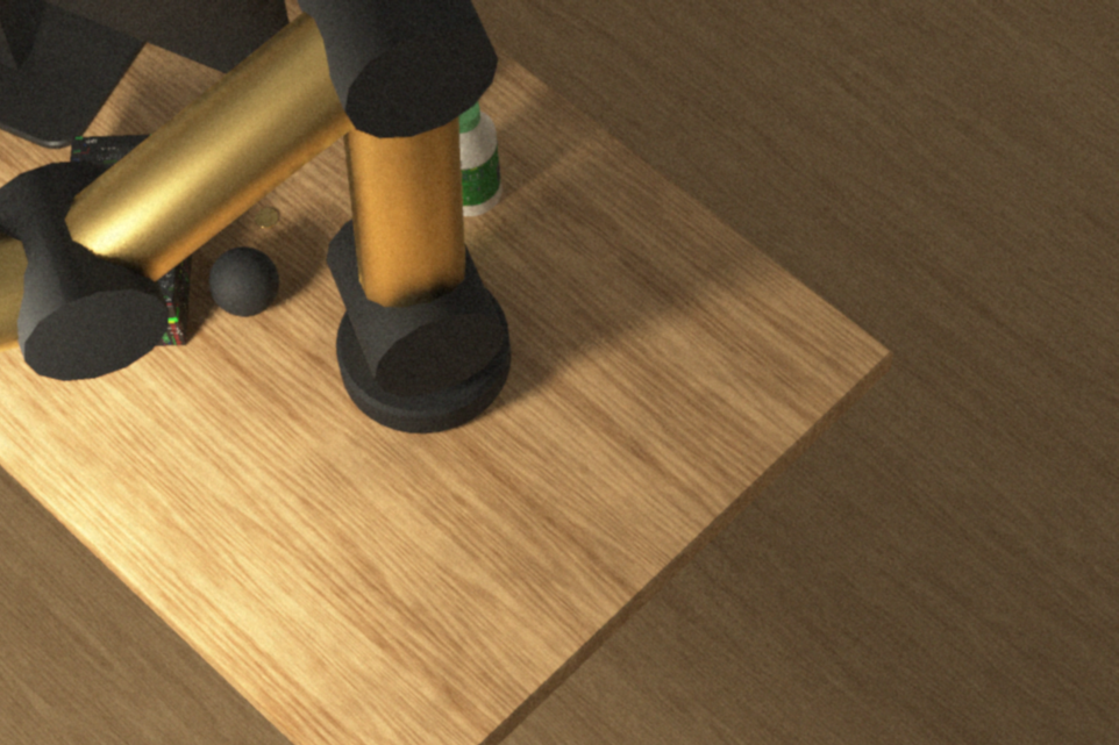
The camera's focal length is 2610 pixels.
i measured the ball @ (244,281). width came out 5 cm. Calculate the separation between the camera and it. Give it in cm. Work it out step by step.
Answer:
Physical size ≈ 5.0 cm (from the question)
Edge pixels: (209, 281), (278, 281)
Apparent size = 278 − 209 = 69 px
Distance = focal length × physical size / apparent size = 2610 × 5.0 / 69 = 189.1 cm
